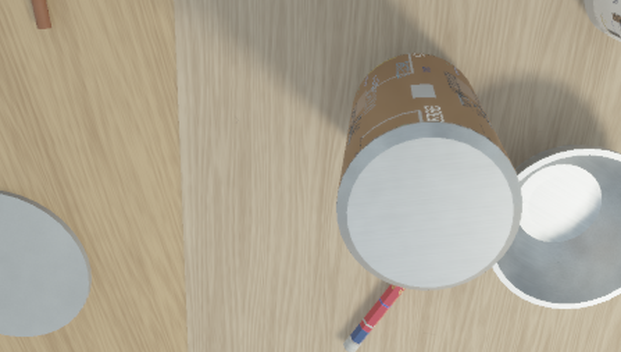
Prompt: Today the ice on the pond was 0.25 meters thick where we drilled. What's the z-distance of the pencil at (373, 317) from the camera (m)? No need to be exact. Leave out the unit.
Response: 0.36

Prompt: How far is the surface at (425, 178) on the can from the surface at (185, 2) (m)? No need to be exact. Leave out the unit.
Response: 0.17

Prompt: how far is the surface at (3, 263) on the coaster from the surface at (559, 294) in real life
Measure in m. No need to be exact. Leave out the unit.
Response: 0.32

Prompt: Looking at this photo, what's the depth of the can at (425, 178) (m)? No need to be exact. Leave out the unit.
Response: 0.2

